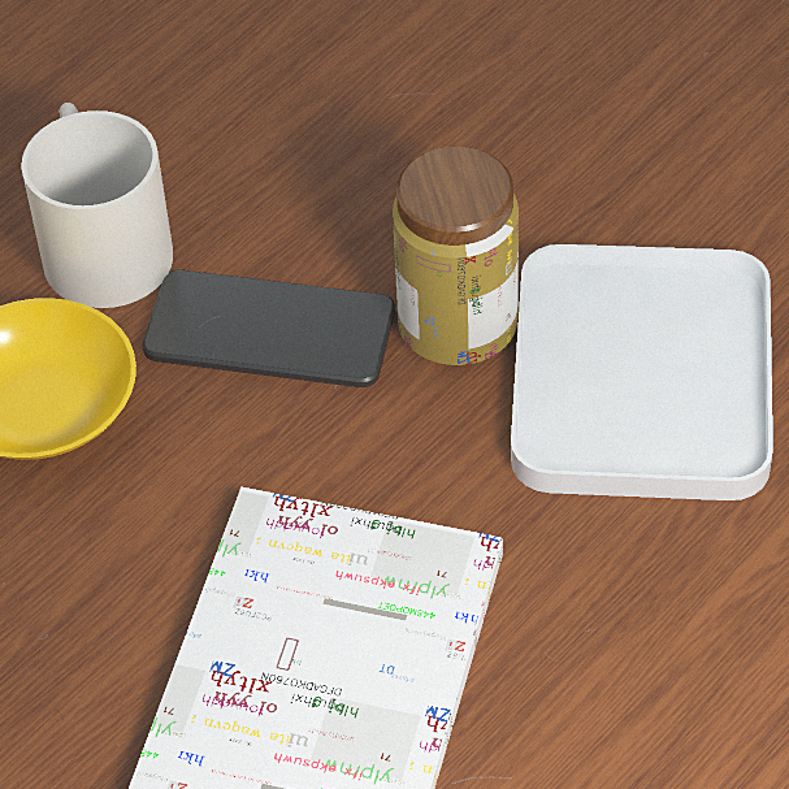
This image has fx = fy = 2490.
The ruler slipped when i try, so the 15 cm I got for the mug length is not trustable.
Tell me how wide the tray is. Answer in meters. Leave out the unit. 0.15
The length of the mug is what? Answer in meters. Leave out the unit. 0.12
